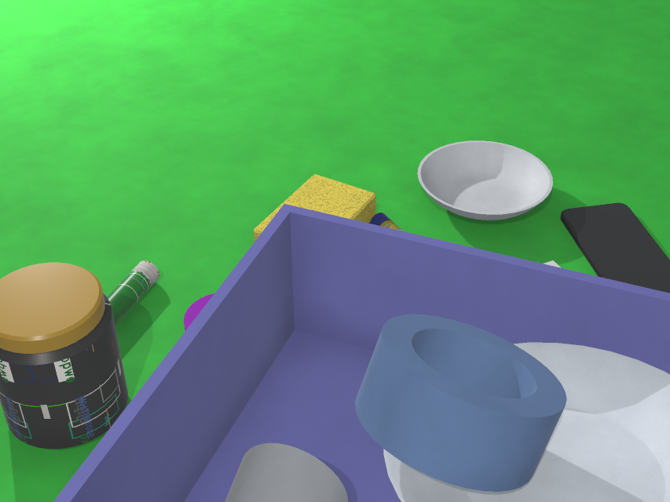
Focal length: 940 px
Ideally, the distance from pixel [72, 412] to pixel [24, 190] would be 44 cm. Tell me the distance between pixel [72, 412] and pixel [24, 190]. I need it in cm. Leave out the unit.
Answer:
35.3
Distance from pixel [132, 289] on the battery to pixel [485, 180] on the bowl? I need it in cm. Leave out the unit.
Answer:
36.7
